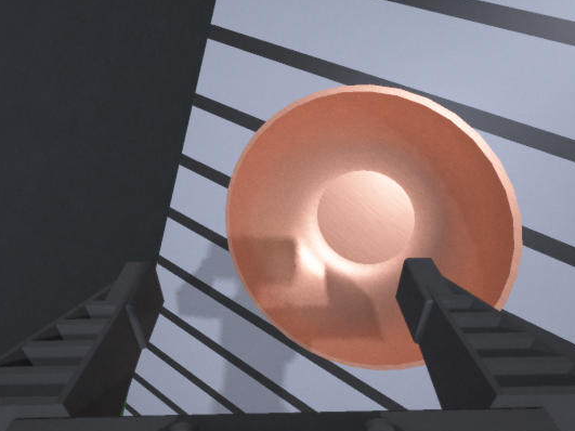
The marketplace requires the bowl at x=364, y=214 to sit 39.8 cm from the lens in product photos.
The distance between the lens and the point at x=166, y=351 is 33.5 cm.
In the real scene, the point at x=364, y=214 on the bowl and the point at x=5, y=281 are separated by 65 cm, point to point.
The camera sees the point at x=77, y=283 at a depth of 71.4 cm.
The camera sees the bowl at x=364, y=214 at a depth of 21.9 cm.
